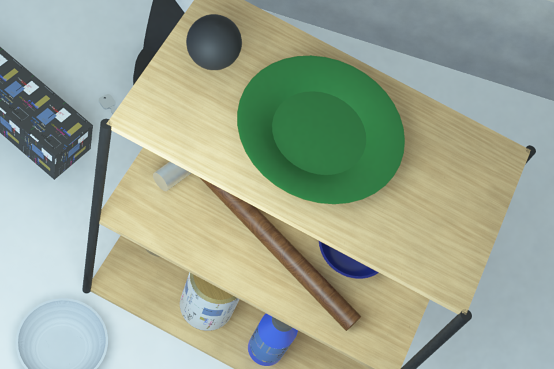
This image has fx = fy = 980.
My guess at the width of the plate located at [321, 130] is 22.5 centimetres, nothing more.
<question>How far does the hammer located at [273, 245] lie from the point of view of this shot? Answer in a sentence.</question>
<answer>That's 115.1 centimetres.</answer>
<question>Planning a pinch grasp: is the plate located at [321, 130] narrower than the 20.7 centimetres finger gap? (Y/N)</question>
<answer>Y</answer>
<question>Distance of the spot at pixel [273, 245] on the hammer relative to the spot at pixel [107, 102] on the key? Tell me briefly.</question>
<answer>45.3 centimetres or so.</answer>
